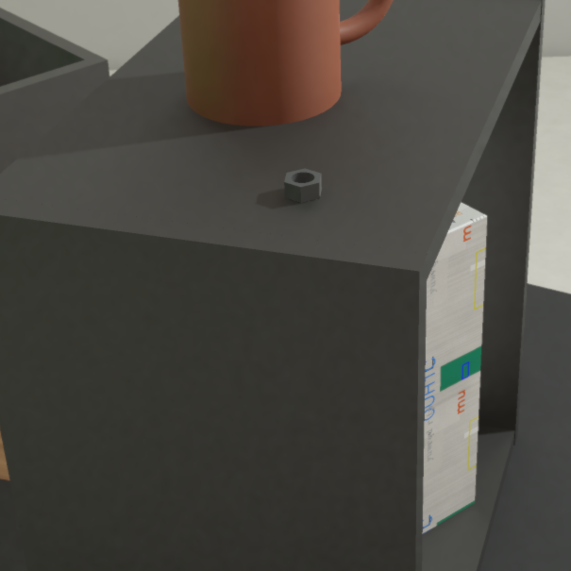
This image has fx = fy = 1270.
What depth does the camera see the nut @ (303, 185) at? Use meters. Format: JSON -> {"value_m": 0.46}
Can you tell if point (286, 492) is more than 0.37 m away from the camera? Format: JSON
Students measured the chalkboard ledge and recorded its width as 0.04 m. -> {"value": true}
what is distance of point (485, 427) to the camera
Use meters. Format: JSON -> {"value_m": 0.78}
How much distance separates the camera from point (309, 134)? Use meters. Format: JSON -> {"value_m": 0.51}
